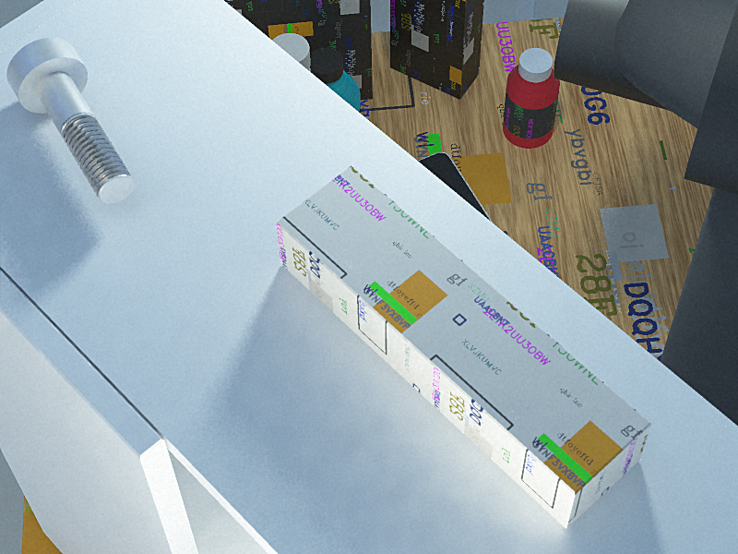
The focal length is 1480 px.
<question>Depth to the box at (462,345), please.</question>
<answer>65.1cm</answer>
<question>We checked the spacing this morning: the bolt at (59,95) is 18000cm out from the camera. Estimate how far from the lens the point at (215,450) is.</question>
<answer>66.7cm</answer>
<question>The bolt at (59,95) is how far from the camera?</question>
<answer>Roughly 74.3cm. The 18000cm figure must have the wrong number or unit.</answer>
